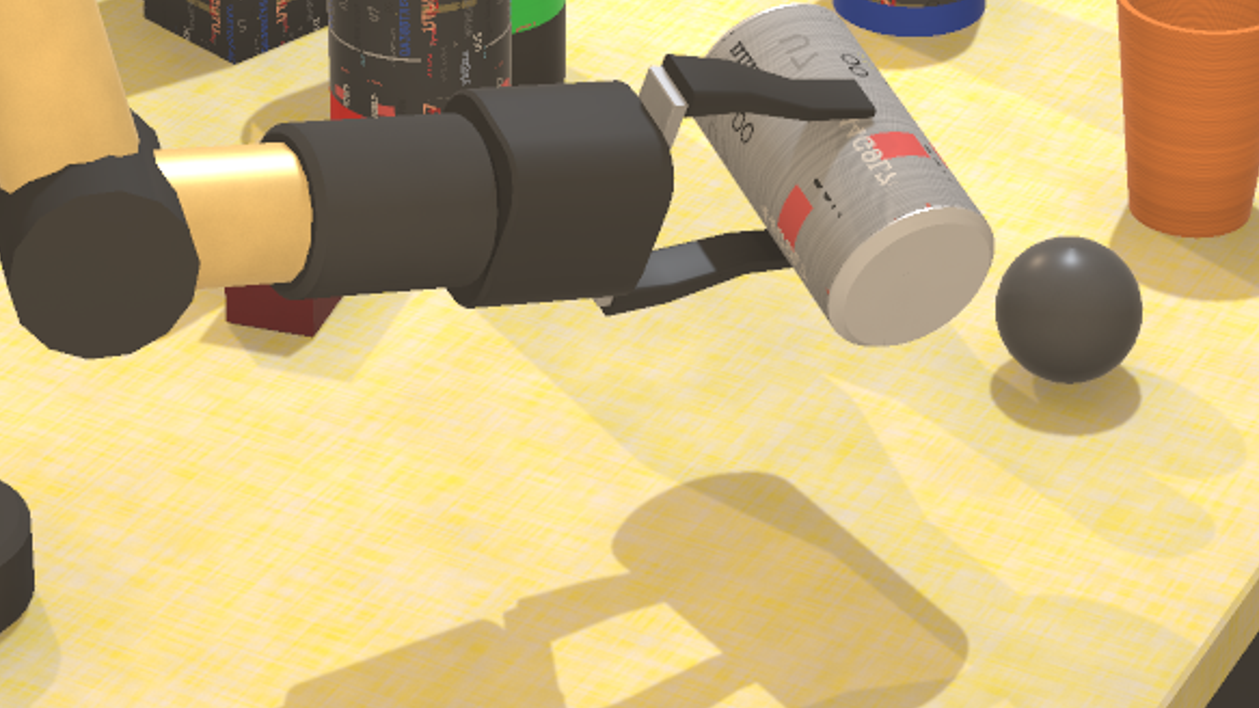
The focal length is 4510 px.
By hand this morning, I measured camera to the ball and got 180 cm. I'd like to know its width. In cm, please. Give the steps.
Depth = 180.0 cm, as given
Opposite edges: (996, 309), (1141, 309)
Span in pixels = 1141 - 996 = 145 px
Real span = depth × span in pixels / focal length = 180.0 × 145 / 4510 = 5.8 cm
